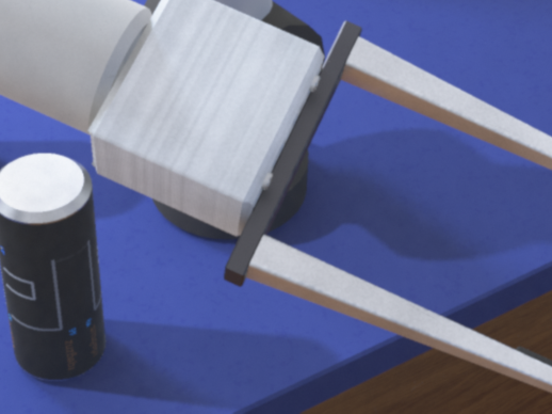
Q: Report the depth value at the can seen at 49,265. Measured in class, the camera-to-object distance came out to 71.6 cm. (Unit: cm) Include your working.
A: Distance from the camera ≈ 71.6 cm (given)
There's nothing to calculate: the depth is 71.6 cm.
